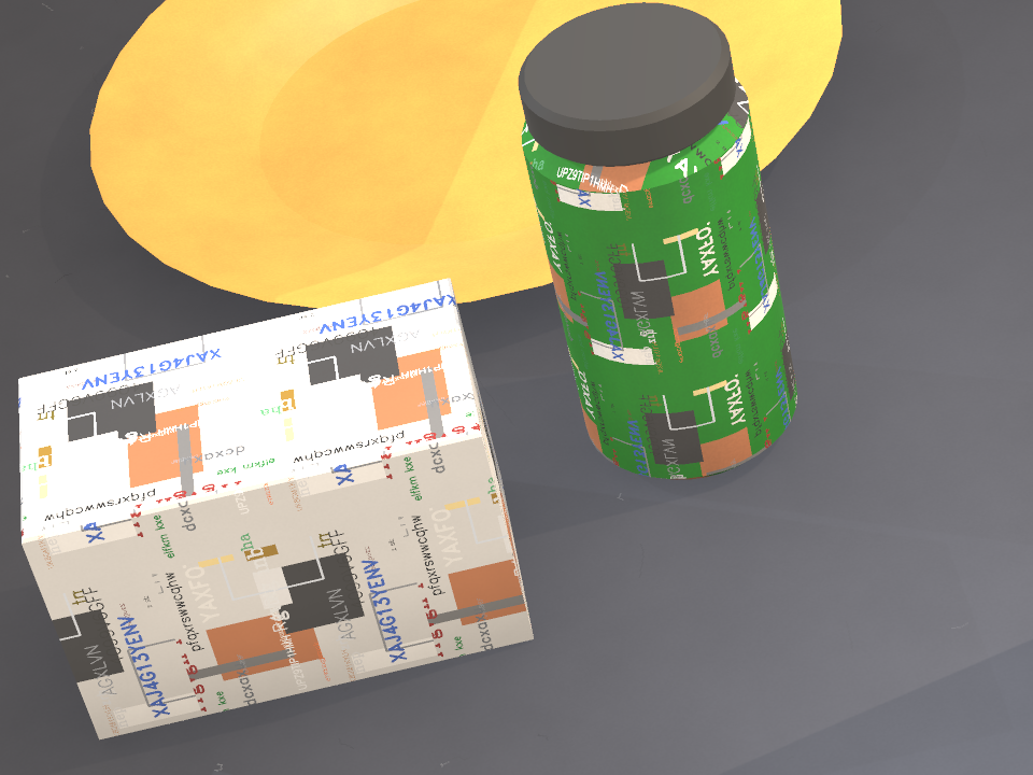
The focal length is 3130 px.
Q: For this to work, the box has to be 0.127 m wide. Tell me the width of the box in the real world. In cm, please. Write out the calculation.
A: Distance from the camera ≈ 81.0 cm
Edge pixels: (30, 566), (495, 457)
Size in pixels = √((495 - 30)² + (566 - 457)²) = 478 px
Physical size = distance from the camera · size in pixels / focal length = 81.0 · 478 / 3130 = 12.4 cm
